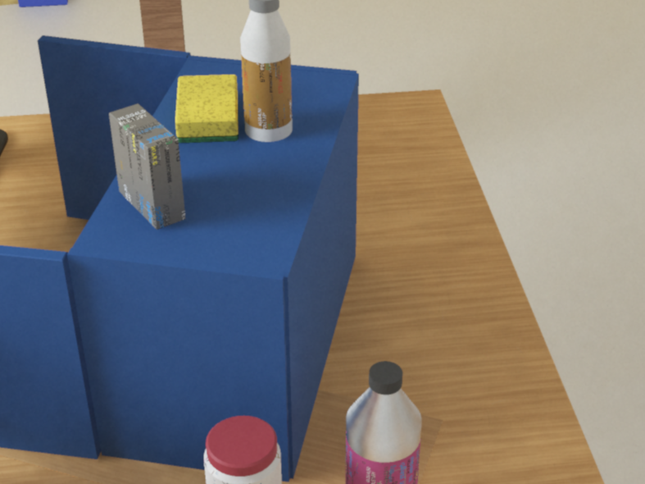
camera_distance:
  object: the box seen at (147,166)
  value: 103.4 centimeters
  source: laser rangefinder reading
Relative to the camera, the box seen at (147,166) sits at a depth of 103.4 centimeters.
